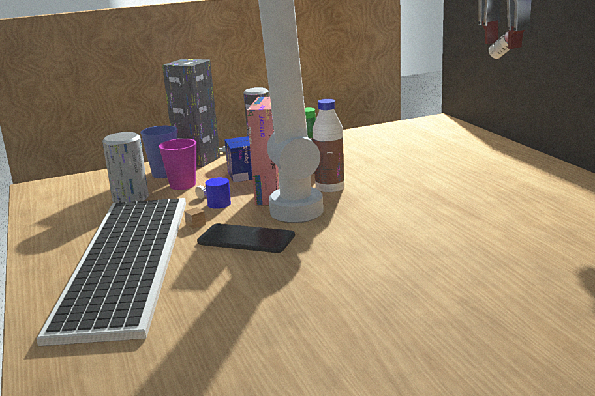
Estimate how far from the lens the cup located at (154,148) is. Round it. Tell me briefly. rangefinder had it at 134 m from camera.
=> Roughly 134 centimetres. The 134 m figure must have the wrong number or unit.
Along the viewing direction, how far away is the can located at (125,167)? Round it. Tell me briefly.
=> Around 121 centimetres.
